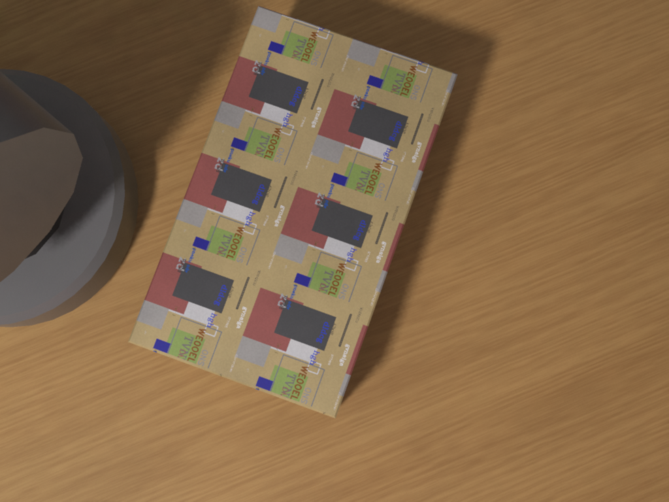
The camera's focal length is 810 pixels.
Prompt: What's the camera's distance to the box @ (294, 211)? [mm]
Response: 378 millimetres

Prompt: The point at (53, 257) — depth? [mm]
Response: 399 millimetres

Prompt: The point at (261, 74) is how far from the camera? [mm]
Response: 386 millimetres

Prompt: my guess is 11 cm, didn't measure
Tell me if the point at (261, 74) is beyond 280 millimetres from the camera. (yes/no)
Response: yes

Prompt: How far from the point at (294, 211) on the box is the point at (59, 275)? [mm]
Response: 122 millimetres

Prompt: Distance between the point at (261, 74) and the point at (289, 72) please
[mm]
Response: 13 millimetres

